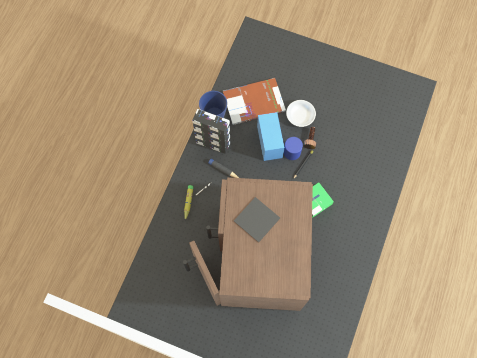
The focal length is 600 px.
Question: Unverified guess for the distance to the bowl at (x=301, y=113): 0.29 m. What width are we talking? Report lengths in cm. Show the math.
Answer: Depth ≈ 189.2 cm
Endpoints: (286, 113), (315, 113)
Apparent span = 315 − 286 = 29 px
Actual span = depth × apparent span / focal length = 189.2 × 29 / 600 = 9.1 cm
